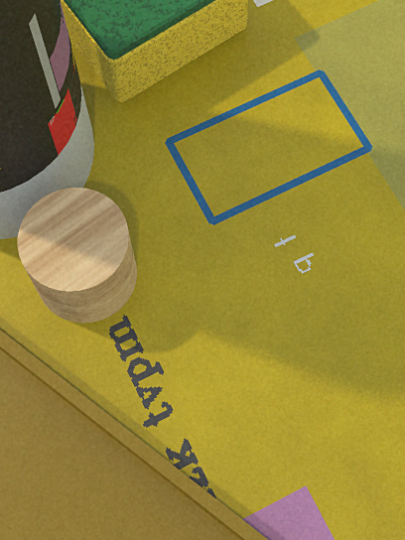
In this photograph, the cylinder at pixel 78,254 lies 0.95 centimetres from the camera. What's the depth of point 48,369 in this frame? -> The depth is 33.9 centimetres.
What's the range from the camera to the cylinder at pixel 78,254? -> Roughly 32.9 centimetres. The 0.95 centimetres figure must have the wrong number or unit.
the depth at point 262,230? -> Maybe 37.1 centimetres.
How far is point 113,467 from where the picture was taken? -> Point 113,467 sits about 33.9 centimetres away.
